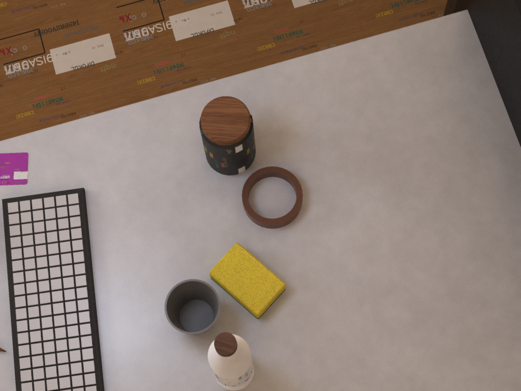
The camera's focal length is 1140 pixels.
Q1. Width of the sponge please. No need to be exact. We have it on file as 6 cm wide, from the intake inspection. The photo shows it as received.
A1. 6 cm.

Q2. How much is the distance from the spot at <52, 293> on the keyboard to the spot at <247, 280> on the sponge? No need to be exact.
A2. 27 cm.

